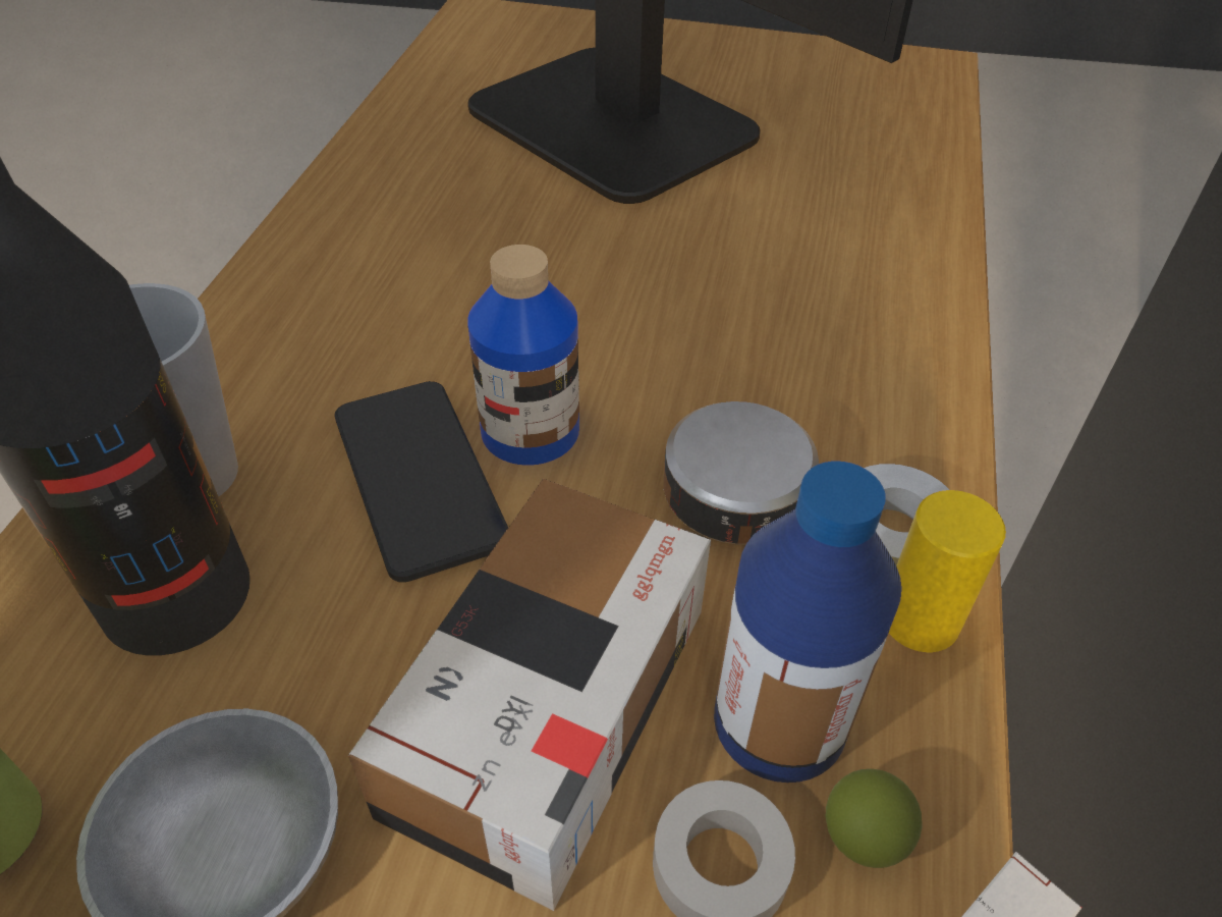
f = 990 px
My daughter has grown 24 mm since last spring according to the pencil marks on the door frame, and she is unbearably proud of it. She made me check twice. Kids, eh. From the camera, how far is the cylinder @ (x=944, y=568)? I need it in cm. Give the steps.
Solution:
Actual size ~ 3.9 cm
Edges: (902, 552), (980, 590)
Size in pixels = sqrt((980 - 902)**2 + (590 - 552)**2) = 87 px
Depth = focal length * actual size / size in pixels = 990 * 3.9 / 87 = 44.4 cm
